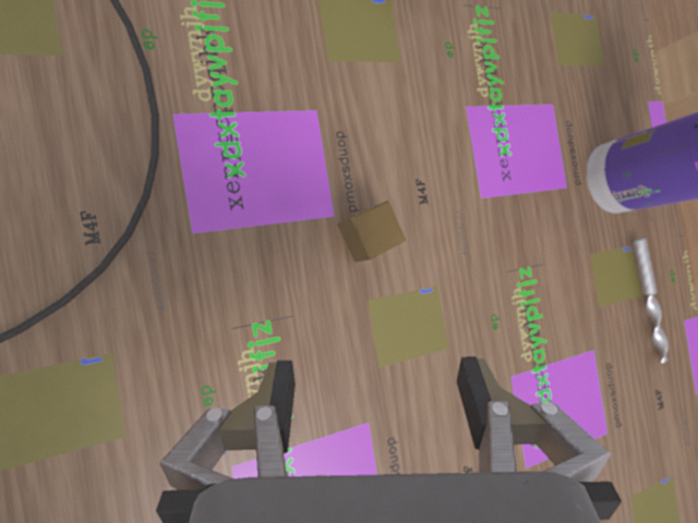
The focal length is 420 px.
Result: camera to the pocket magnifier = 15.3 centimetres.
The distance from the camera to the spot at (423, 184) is 27.2 centimetres.
